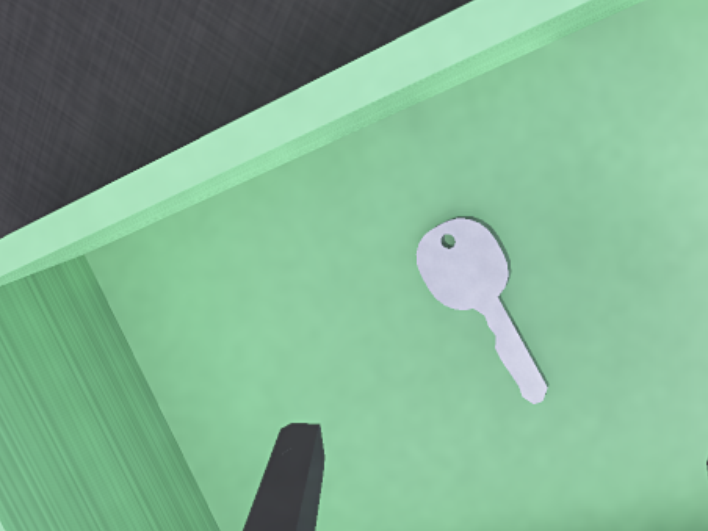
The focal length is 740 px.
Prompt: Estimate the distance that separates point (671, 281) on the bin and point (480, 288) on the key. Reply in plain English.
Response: I get 4.7 cm.

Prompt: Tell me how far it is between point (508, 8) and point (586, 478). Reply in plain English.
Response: approx 13.5 cm

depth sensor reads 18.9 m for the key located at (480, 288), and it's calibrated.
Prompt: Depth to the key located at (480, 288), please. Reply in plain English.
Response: About 18.9 cm, going by the photo. Is 18.9 m a typo?

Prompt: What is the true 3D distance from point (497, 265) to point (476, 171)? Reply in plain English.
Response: 2.4 cm

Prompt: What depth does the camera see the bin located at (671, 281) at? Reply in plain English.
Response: Around 16.9 cm.

